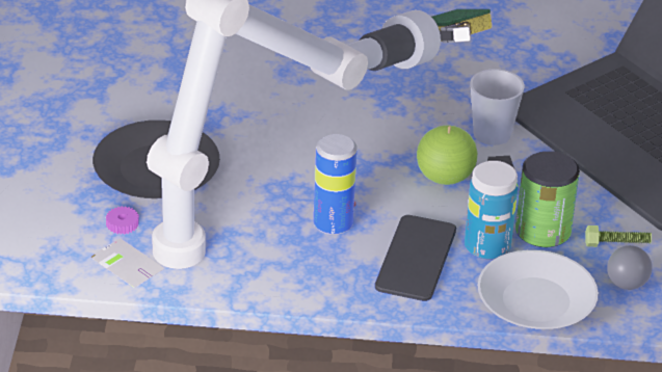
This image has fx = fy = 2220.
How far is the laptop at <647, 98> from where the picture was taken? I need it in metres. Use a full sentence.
Along the camera's viewing axis, the laptop at <647, 98> is 3.15 m out.
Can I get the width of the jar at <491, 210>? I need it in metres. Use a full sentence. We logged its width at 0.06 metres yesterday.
The width across the jar at <491, 210> works out to 0.06 m.
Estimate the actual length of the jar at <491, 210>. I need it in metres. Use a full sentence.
The overall length of the jar at <491, 210> works out to 0.13 m.
